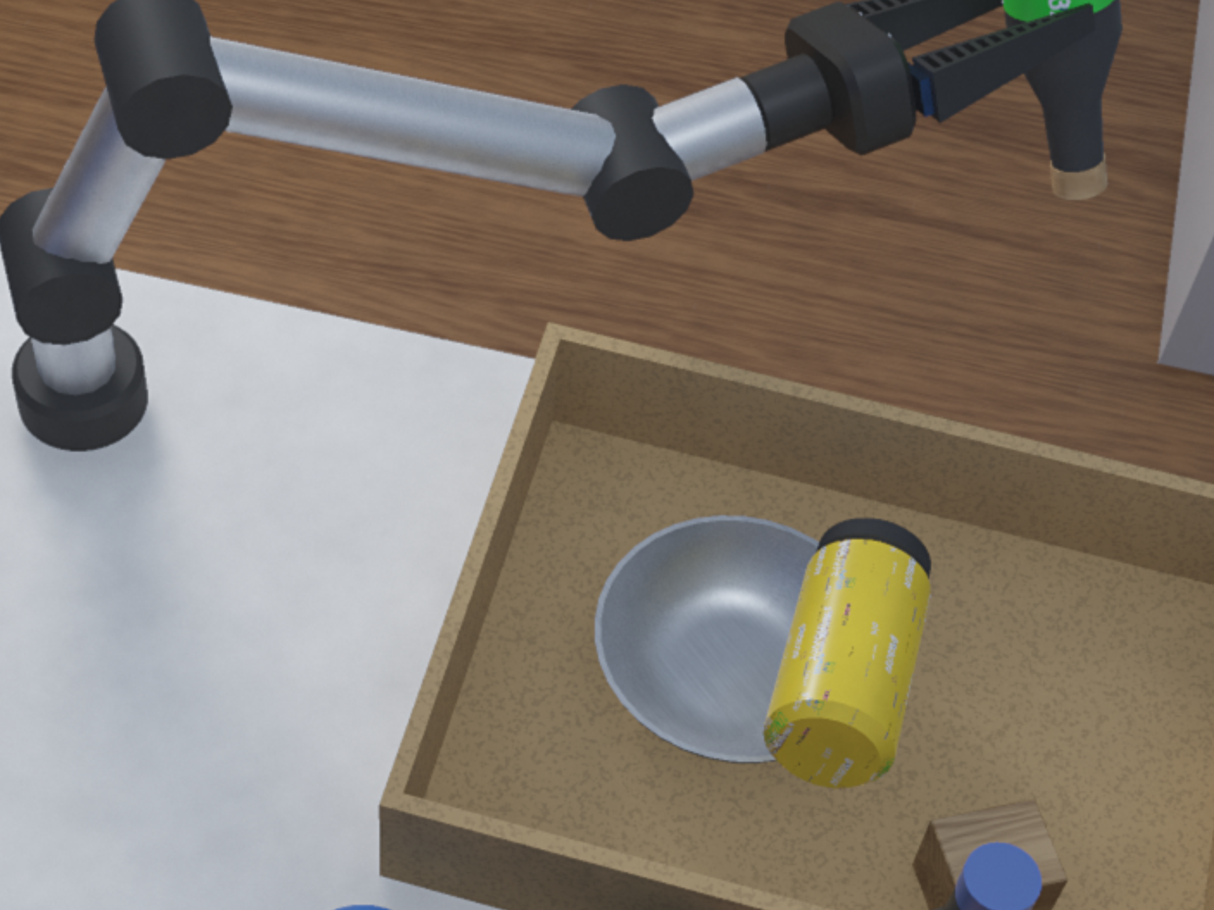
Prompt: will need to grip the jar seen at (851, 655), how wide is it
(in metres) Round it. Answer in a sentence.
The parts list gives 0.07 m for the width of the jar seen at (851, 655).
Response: The width of the jar seen at (851, 655) is 0.07 m.

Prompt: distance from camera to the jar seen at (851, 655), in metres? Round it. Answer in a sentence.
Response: The depth of the jar seen at (851, 655) is 1.28 m.

